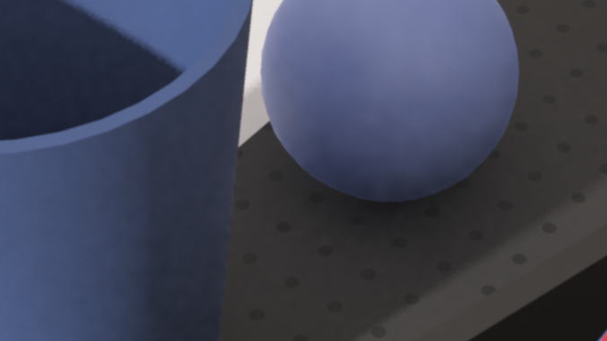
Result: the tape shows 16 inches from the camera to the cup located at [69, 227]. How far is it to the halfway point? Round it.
8 inches
